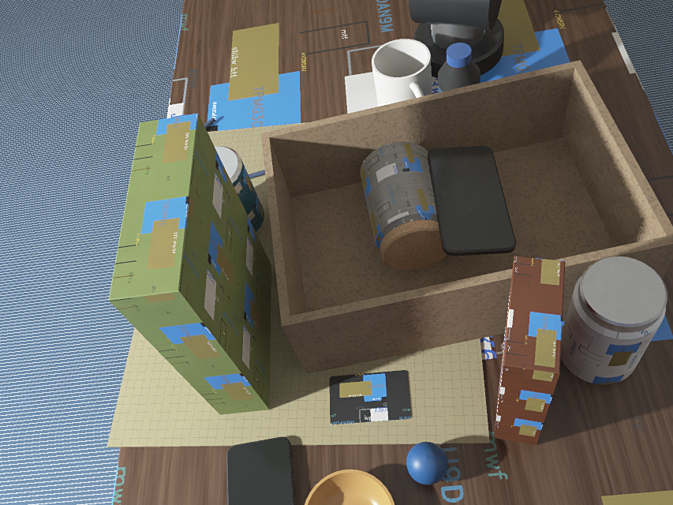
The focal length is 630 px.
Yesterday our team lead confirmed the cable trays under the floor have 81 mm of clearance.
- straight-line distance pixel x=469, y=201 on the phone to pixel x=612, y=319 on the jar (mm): 211
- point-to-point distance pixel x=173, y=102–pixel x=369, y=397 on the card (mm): 580
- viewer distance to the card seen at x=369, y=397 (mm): 677
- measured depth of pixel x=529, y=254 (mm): 735
